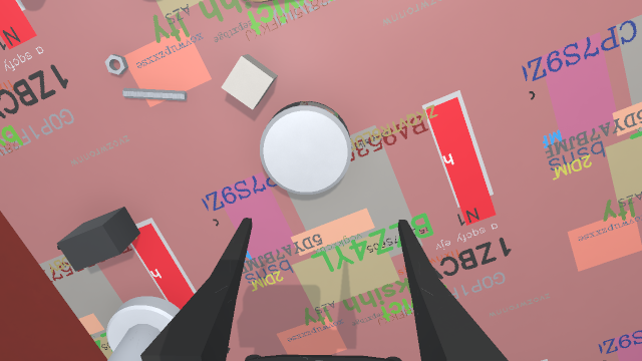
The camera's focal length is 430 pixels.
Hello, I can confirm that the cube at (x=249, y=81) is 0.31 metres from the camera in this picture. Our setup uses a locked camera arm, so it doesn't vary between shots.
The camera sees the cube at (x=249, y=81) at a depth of 0.31 metres.
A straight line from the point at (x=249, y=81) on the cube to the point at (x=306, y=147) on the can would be 0.064 metres long.
